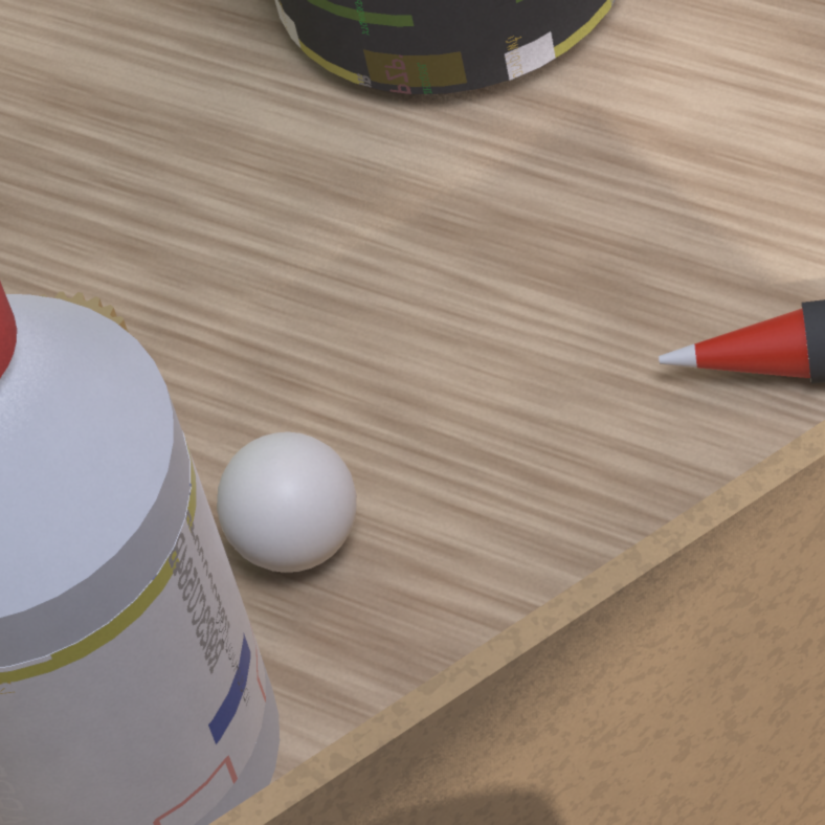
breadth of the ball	1.1 inches
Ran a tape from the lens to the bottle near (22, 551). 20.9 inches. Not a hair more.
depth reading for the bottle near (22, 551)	20.9 inches
